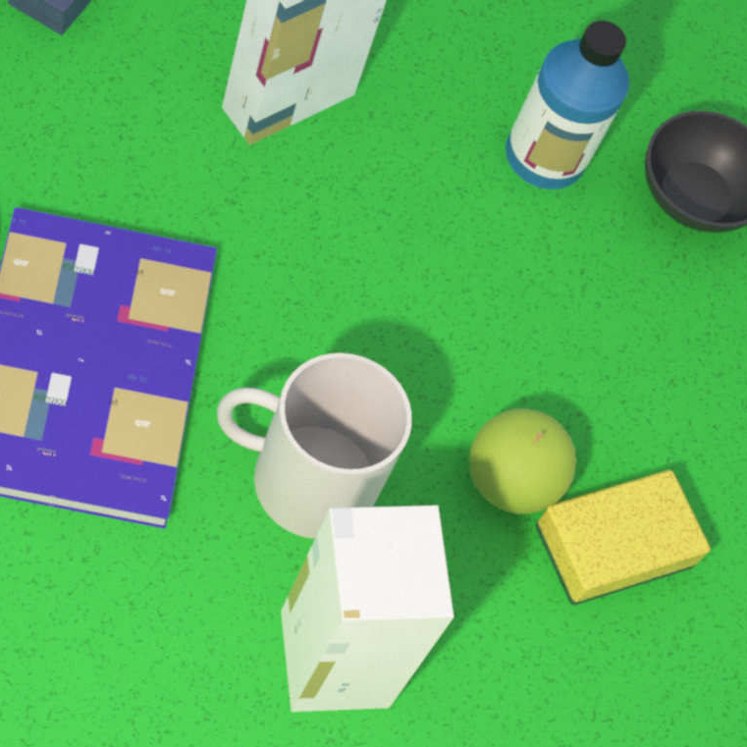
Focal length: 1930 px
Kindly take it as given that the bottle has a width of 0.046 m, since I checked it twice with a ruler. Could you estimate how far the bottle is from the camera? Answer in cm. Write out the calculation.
Actual size ≈ 4.6 cm (given)
Edge pixels: (533, 84), (610, 123)
Apparent size = √((610 − 533)² + (123 − 84)²) = 86 px
Distance = focal length × actual size / apparent size = 1930 × 4.6 / 86 = 103.2 cm
